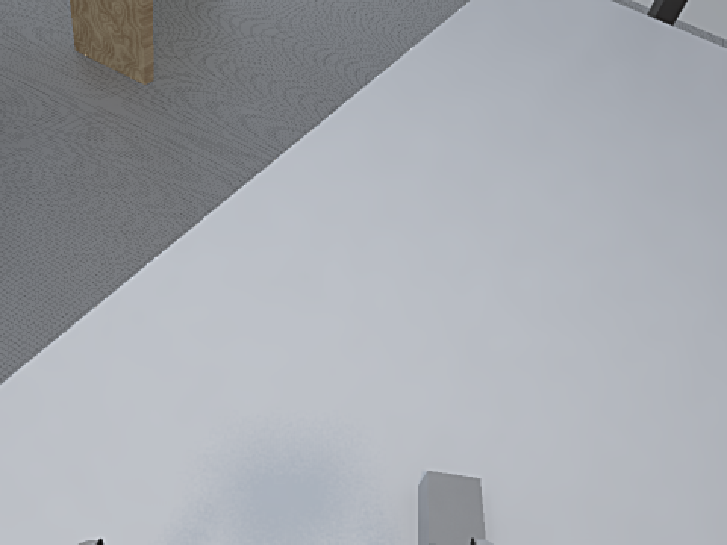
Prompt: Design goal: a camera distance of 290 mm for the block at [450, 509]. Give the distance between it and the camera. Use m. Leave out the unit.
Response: 0.358

